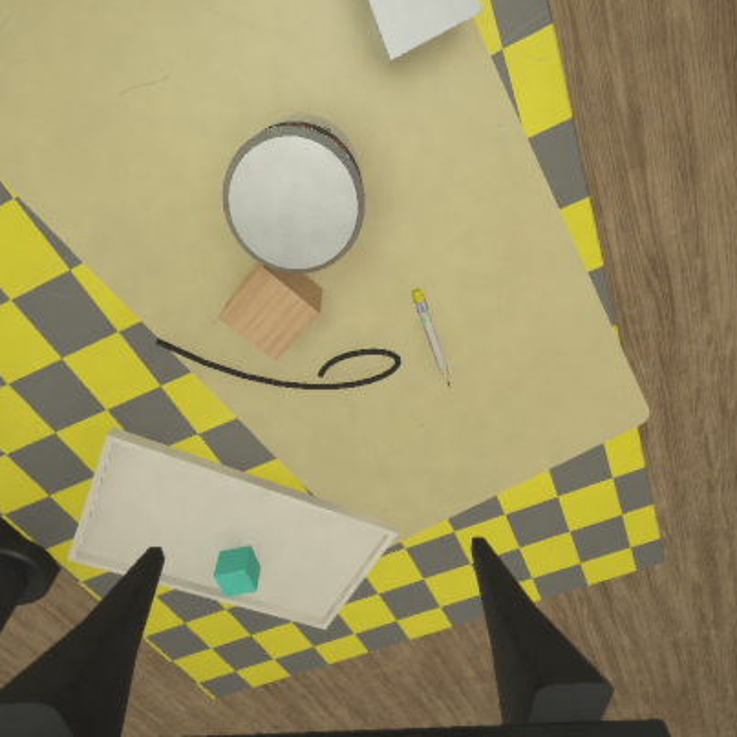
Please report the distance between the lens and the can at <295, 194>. 26.3 cm
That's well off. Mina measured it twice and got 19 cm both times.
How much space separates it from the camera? 19 cm
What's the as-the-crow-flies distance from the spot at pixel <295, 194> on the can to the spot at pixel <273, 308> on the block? 7.8 cm
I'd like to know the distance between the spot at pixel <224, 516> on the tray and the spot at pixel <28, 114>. 26.6 cm
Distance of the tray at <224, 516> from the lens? 37 cm
